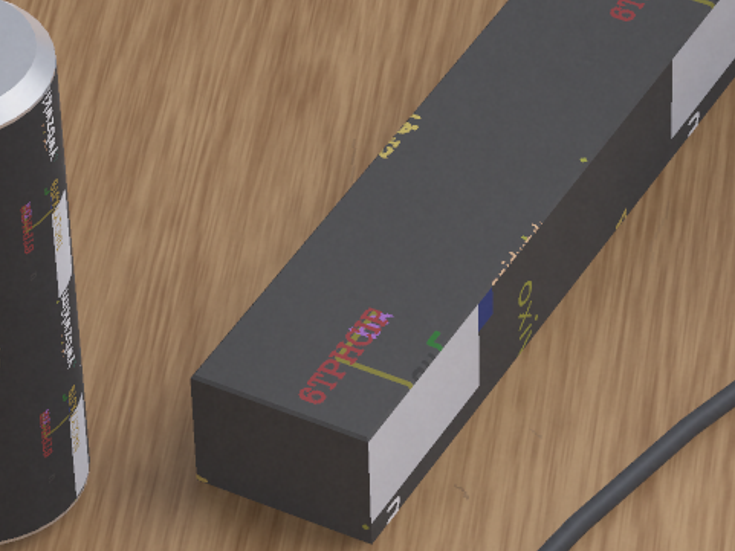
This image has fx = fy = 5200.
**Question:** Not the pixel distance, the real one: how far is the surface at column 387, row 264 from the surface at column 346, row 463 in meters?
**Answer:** 0.06

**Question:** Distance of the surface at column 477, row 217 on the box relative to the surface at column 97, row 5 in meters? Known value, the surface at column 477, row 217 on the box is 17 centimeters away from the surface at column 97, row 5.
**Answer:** 0.17

